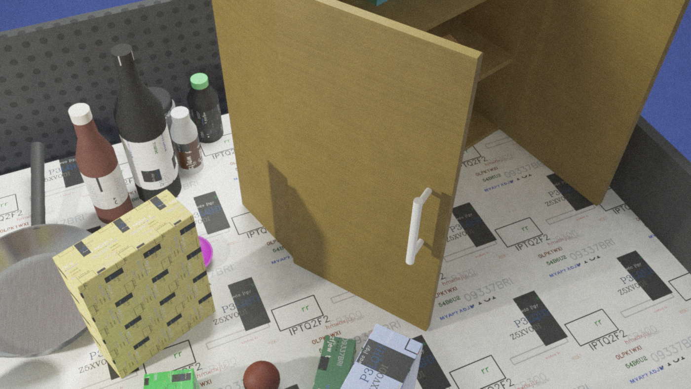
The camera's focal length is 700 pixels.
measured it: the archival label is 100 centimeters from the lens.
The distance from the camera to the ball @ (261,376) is 95.3 centimeters.
